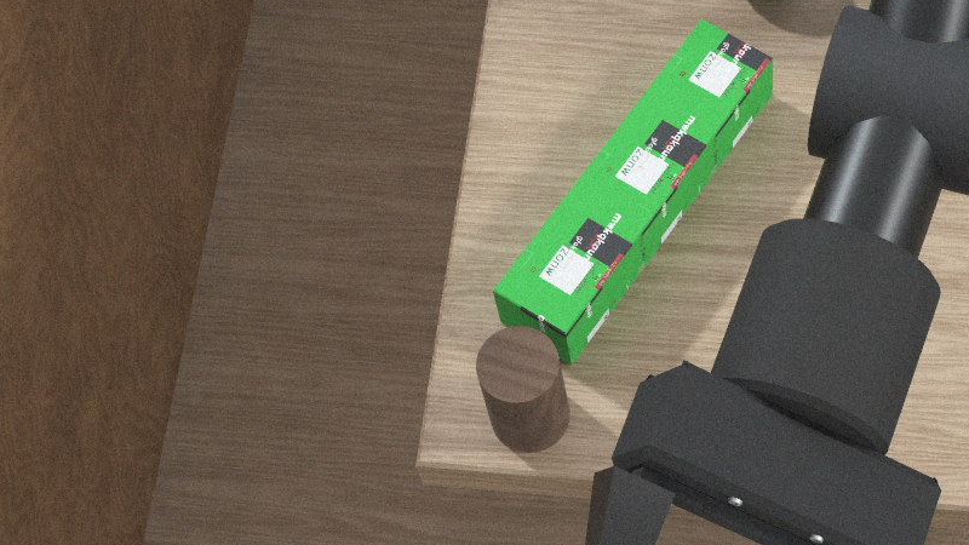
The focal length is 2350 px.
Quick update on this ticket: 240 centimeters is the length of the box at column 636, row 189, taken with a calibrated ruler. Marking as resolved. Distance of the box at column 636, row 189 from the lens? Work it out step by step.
240 centimeters can't be right, so I'll go by the picture.
True size ≈ 18.6 cm
Endpoints: (532, 327), (745, 43)
Apparent size = √((745 - 532)² + (327 - 43)²) = 355 px
Depth = focal length · true size / apparent size = 2350 · 18.6 / 355 = 123.1 cm
